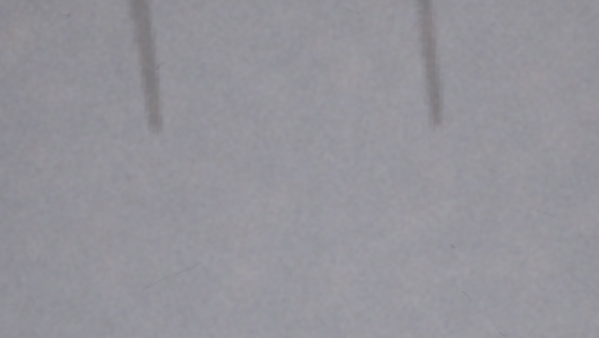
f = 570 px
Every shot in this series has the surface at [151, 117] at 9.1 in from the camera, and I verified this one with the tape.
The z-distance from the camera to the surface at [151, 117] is 9.1 in.
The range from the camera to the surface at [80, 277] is 9 in.
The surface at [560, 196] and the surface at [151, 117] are 6.9 in apart.
